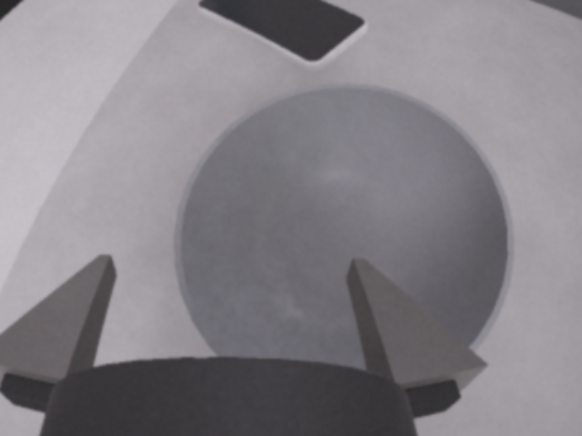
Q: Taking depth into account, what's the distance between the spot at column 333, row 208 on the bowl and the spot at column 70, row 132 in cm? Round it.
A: approx 21 cm
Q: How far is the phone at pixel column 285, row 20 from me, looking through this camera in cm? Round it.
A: Maybe 24 cm.
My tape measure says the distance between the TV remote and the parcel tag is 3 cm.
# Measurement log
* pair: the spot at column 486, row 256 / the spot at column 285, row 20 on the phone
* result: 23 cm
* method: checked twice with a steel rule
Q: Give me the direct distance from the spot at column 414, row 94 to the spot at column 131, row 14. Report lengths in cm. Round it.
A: Straight line: 30 cm.
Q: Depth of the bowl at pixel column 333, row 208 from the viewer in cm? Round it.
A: 20 cm.
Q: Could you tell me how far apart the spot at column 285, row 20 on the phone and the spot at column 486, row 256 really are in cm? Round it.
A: I get 23 cm.
